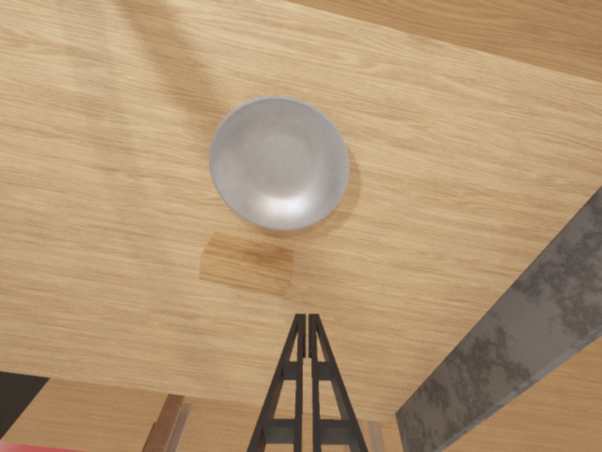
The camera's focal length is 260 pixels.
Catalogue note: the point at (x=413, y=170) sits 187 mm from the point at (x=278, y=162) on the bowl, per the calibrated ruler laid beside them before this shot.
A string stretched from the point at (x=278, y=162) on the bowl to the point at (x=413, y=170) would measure 187 mm.
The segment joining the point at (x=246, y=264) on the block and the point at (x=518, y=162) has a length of 402 mm.
